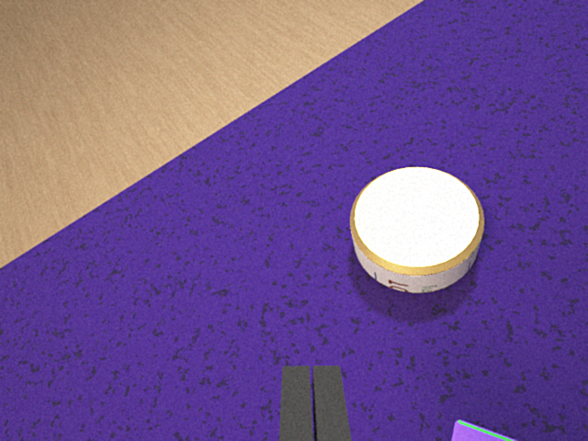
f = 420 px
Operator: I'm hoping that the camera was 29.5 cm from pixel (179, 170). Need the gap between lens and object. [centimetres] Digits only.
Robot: 39.6
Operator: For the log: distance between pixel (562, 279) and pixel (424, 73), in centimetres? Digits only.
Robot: 22.5
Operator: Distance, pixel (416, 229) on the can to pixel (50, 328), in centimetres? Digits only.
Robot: 29
